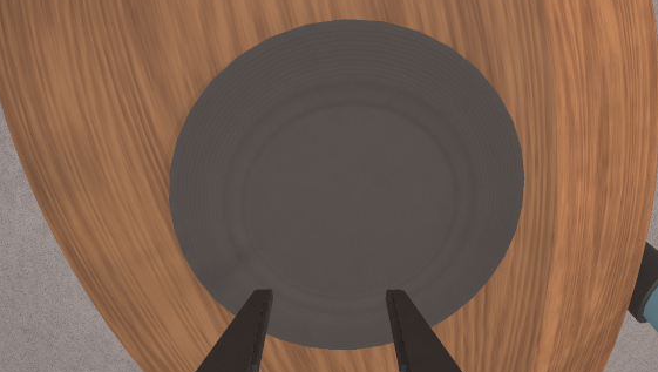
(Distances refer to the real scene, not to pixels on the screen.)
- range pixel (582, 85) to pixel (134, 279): 0.405 m
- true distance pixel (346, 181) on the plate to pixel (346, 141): 0.027 m
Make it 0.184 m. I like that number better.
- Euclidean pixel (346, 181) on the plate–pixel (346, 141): 0.027 m
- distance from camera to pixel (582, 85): 0.21 m
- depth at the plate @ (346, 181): 0.229 m
